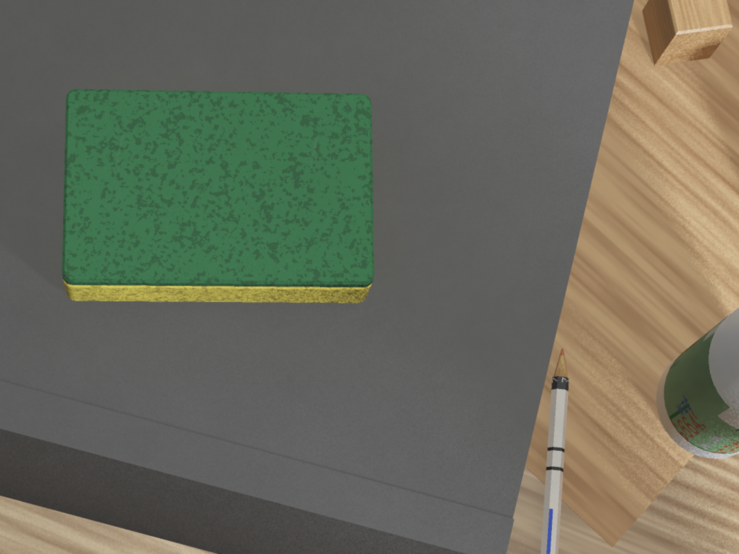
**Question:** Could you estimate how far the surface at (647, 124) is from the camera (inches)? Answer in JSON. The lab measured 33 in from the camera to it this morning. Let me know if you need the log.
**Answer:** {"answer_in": 33}

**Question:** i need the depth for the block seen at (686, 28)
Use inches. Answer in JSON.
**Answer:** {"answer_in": 31.8}

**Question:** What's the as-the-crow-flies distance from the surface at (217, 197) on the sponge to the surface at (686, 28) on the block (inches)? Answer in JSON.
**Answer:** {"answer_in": 11.5}

